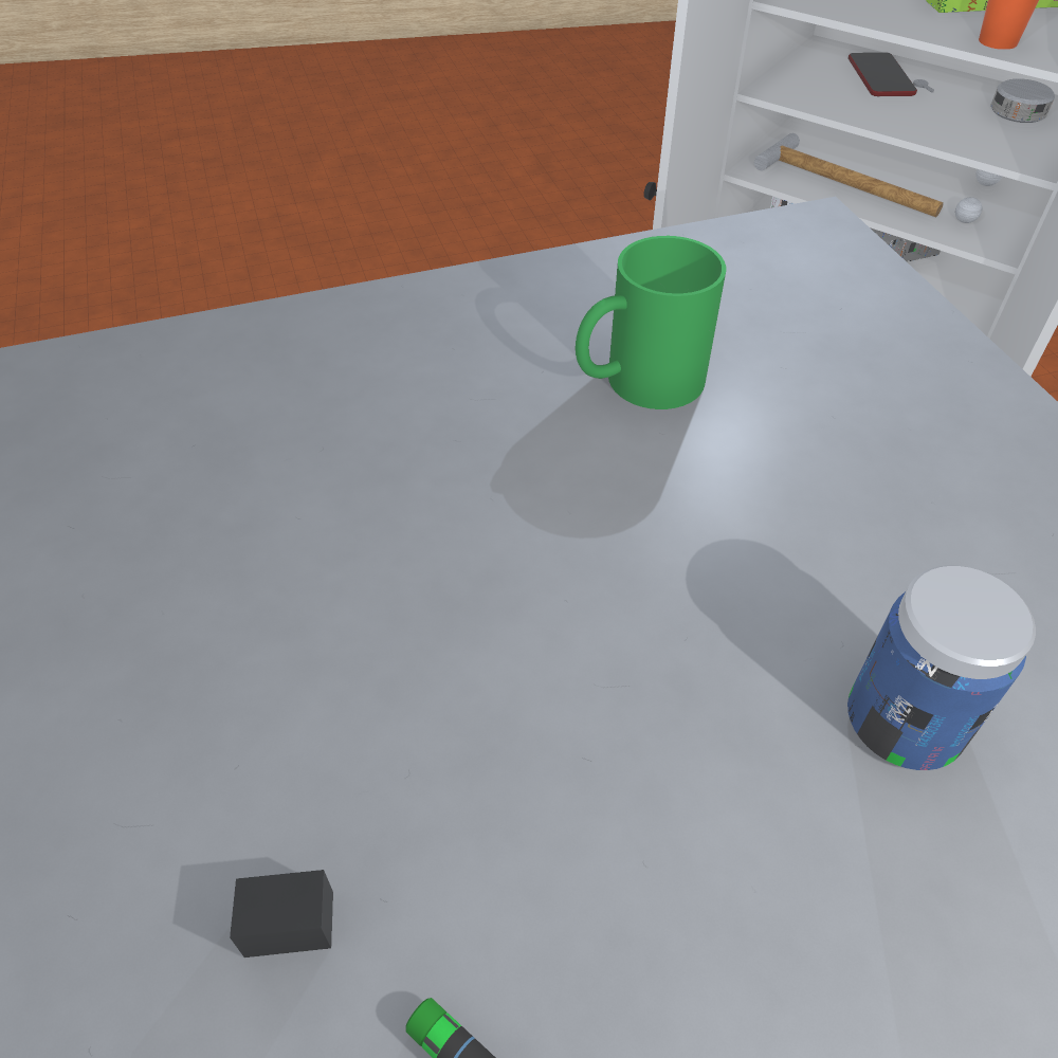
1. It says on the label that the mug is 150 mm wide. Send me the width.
150 mm
